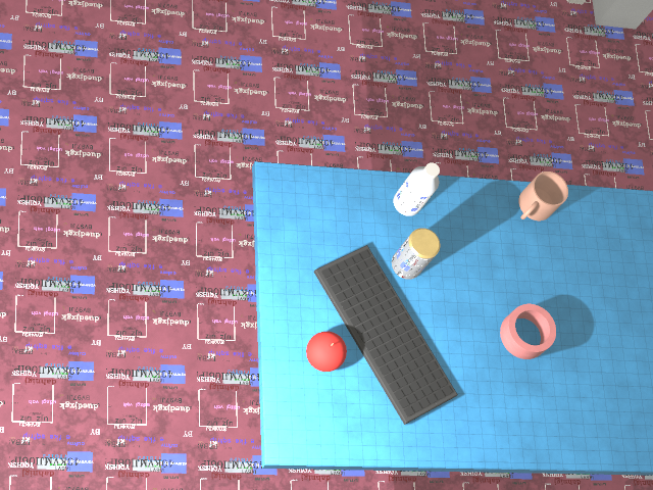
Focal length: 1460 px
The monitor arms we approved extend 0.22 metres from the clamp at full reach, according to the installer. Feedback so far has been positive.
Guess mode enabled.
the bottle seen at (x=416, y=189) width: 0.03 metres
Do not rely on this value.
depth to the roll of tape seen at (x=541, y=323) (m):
3.03
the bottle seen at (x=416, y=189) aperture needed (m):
0.06
